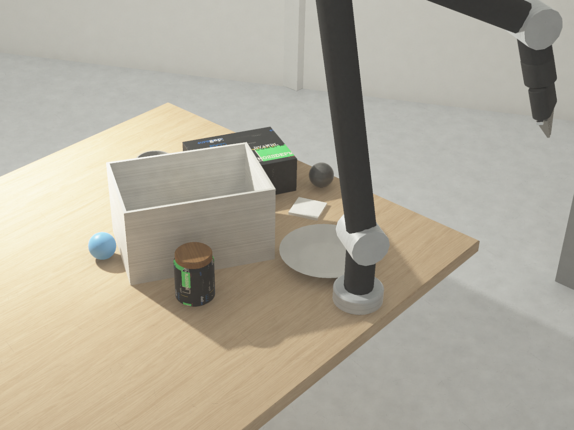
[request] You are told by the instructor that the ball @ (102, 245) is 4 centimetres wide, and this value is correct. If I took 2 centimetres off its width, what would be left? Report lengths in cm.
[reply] 2 centimetres
